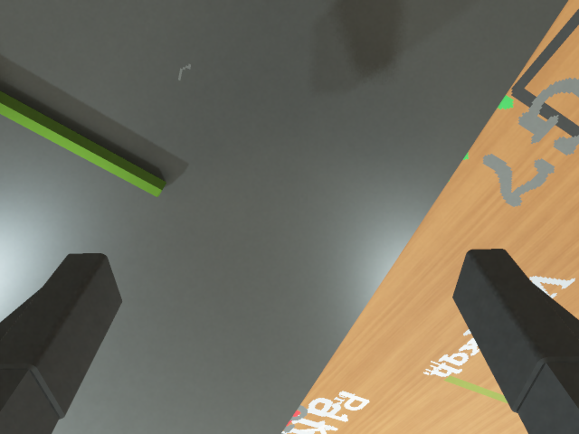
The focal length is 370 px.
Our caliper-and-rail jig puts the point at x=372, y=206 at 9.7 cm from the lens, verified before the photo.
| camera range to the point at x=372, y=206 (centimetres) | 9.7 |
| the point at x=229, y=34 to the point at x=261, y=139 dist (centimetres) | 2.3 |
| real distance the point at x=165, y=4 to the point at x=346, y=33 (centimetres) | 3.6 |
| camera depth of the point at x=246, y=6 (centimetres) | 7.2 |
